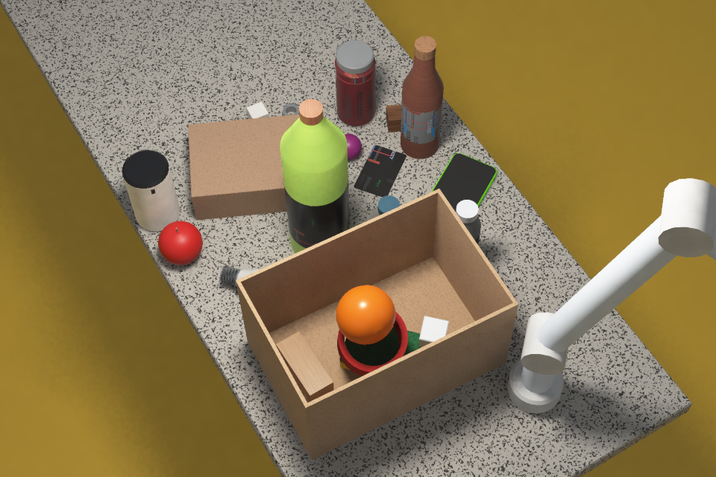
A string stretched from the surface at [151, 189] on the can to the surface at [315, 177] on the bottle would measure 0.9 feet.
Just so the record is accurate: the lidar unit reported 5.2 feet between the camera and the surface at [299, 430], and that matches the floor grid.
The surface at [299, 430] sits 5.2 feet from the camera.
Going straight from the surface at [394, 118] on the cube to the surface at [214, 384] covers 2.8 feet.
